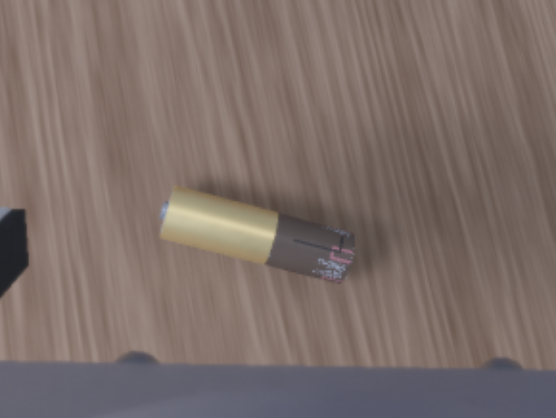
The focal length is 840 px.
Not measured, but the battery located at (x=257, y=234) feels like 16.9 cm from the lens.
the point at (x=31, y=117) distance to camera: 22.9 cm
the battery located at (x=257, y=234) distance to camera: 21.9 cm
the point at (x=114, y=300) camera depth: 22.4 cm
